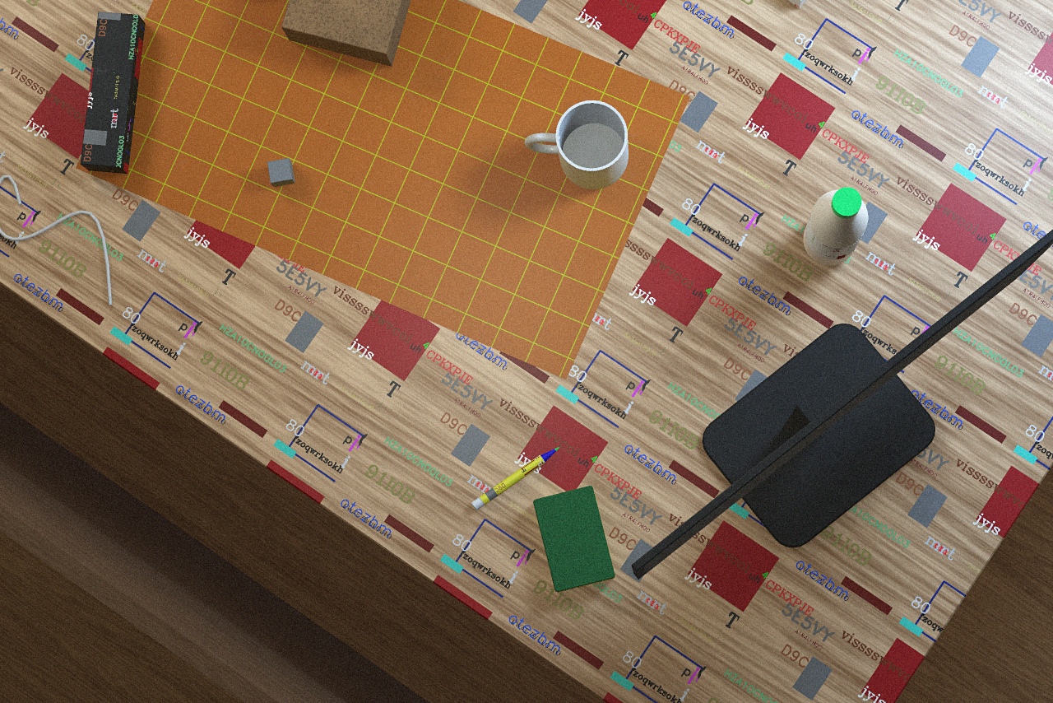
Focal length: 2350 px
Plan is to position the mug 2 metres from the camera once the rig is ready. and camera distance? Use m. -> Around 2.7 metres.
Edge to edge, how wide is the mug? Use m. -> Around 0.1 metres.
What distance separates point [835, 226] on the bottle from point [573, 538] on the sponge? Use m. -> Around 0.4 metres.
